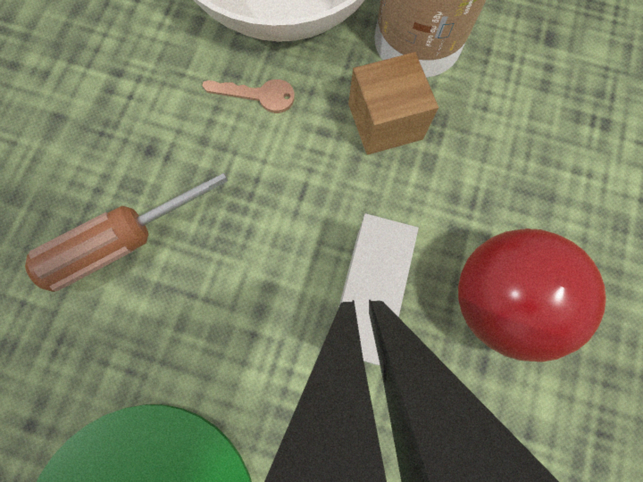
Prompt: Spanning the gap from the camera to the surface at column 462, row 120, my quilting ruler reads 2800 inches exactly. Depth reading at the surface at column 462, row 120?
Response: Roughly 9.3 inches. The 2800 inches figure must have the wrong number or unit.

